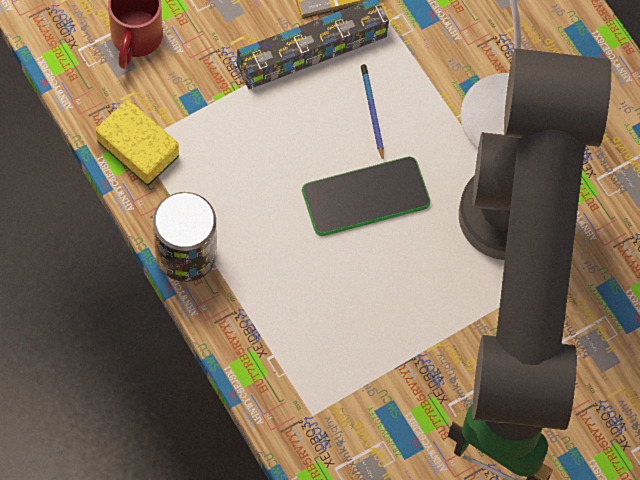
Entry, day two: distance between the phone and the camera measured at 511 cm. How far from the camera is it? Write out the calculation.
Distance ≈ 511.0 cm (your figure)
So the depth is 511.0 cm.
